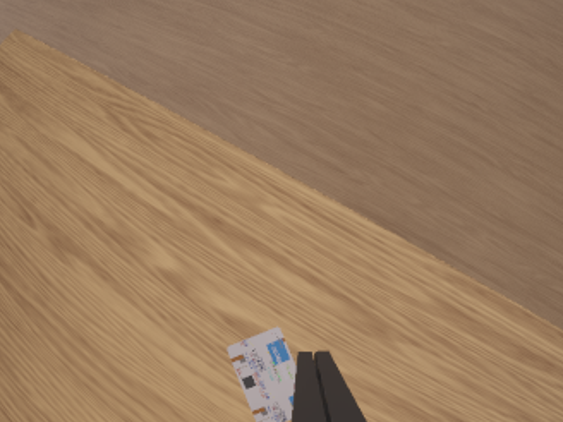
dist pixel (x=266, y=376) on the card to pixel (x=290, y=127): 115.9 cm
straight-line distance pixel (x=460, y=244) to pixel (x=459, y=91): 58.1 cm
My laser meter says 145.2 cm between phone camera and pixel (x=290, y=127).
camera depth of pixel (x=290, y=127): 145.2 cm
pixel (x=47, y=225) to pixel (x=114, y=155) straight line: 11.7 cm
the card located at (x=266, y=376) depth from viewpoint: 37.9 cm
